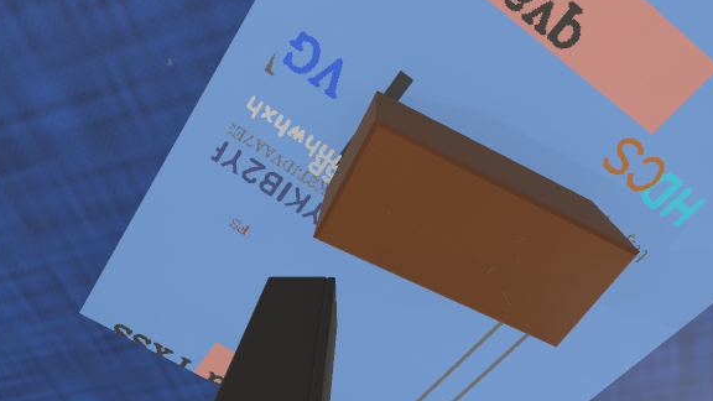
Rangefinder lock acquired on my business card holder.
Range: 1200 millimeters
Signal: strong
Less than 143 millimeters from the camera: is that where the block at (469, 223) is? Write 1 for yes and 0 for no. 1
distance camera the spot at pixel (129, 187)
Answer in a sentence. The camera sees the spot at pixel (129, 187) at a depth of 141 millimeters.
